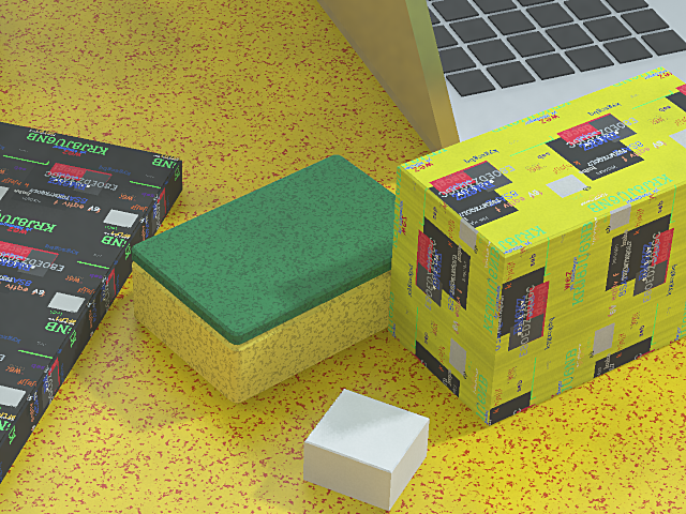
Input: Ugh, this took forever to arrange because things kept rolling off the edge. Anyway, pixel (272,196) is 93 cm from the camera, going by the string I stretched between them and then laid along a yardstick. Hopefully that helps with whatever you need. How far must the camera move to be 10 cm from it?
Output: 83 cm
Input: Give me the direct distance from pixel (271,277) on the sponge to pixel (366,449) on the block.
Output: Around 9.4 cm
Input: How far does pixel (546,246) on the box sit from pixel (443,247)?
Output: Around 4.7 cm
